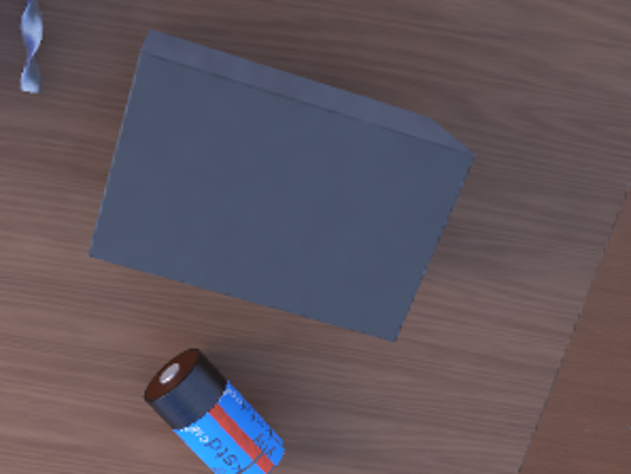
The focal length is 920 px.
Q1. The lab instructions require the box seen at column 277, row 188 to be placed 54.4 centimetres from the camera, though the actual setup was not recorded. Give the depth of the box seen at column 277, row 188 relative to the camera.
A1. Roughly 32.1 centimetres from the viewpoint.

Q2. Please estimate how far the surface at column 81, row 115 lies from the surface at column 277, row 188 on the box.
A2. 10.2 centimetres

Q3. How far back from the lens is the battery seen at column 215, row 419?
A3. Around 38.8 centimetres.

